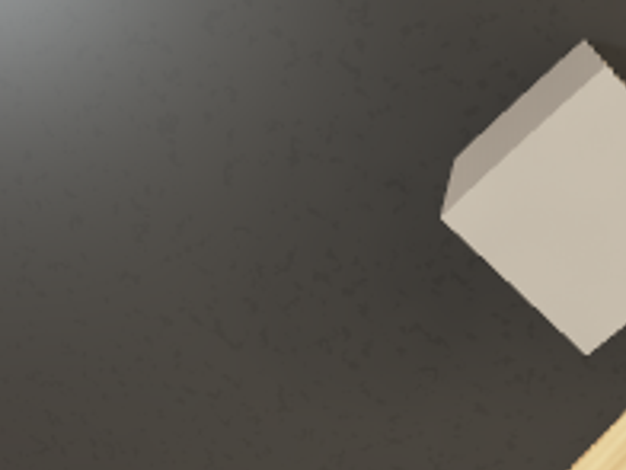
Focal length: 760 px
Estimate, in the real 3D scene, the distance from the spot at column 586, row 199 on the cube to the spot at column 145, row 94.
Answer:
3.1 inches
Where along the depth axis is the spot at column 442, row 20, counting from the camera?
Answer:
4.6 inches
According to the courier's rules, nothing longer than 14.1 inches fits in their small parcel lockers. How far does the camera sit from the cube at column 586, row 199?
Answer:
3.6 inches
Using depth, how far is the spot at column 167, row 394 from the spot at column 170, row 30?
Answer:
2.9 inches
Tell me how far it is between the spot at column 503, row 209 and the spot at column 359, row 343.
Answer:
2.1 inches
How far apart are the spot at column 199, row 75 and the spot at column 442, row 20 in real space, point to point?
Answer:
1.6 inches
